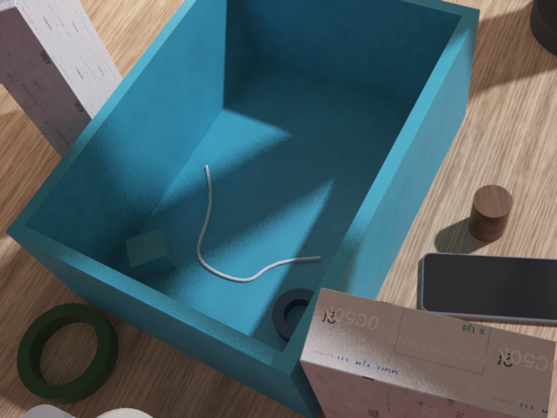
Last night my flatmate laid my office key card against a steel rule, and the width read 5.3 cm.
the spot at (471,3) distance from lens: 86.3 cm
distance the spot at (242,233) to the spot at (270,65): 25.3 cm
